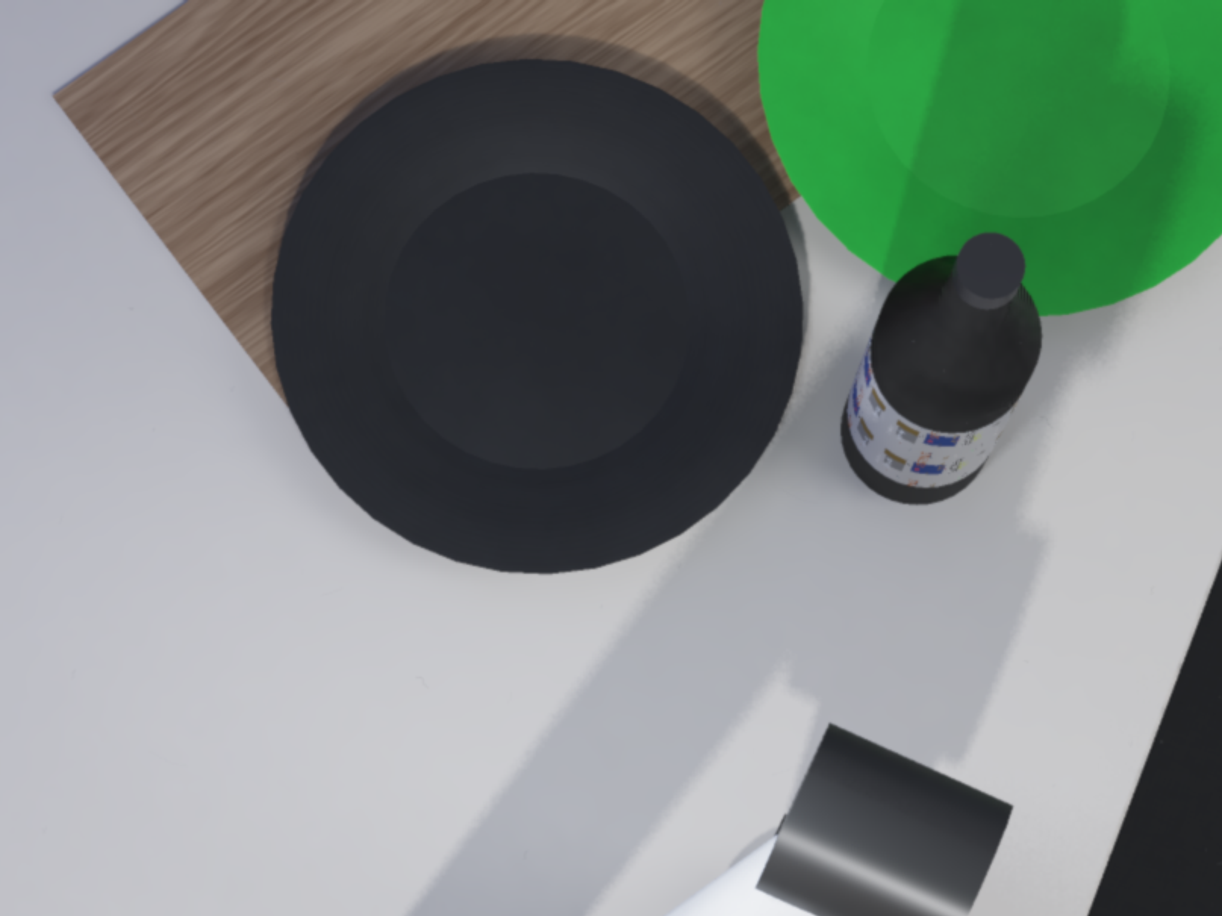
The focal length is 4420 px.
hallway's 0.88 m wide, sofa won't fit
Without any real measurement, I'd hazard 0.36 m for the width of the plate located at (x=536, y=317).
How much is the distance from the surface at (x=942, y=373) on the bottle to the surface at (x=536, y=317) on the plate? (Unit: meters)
0.28 m
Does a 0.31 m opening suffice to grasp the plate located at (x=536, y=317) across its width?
yes
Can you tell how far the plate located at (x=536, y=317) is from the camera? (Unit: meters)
2.21 m
